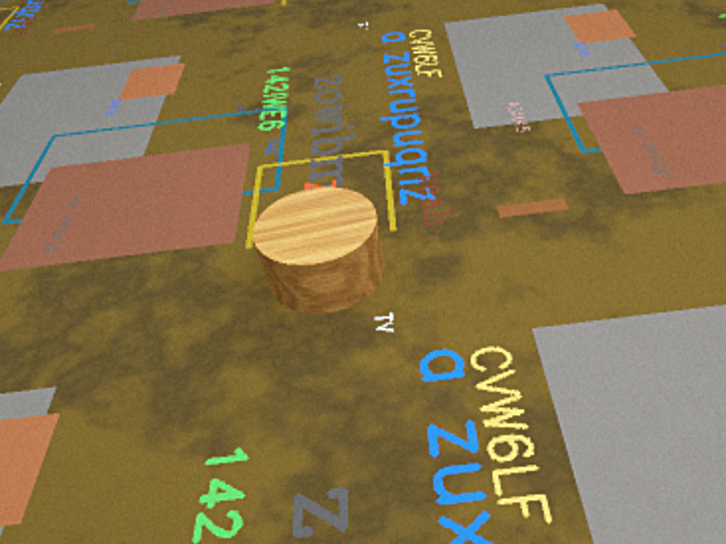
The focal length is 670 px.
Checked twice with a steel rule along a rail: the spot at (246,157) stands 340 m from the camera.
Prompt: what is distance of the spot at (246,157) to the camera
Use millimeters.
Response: About 344 millimetres, going by the photo. Is 340 m a typo?

